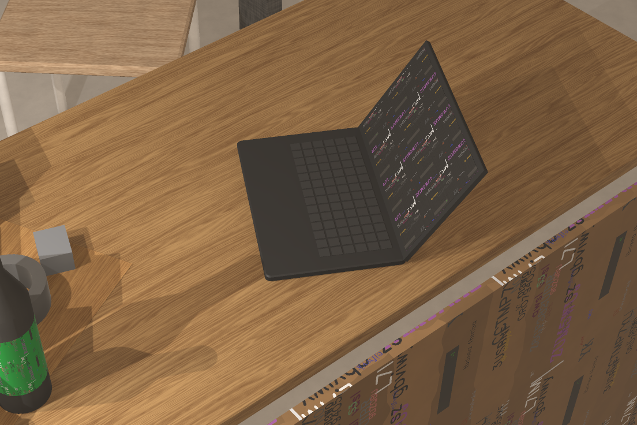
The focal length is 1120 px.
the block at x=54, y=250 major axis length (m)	0.07
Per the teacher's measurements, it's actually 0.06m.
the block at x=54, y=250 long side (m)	0.06
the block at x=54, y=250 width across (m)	0.04
